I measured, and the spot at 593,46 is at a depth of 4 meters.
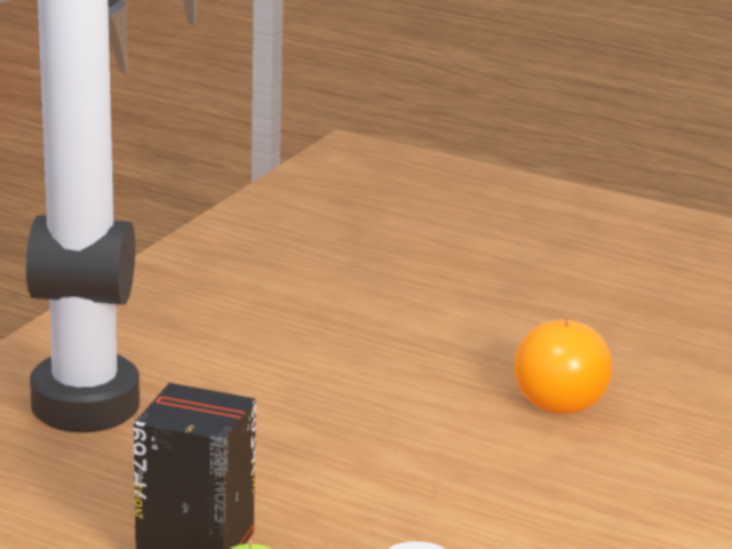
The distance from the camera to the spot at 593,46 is 4 meters.
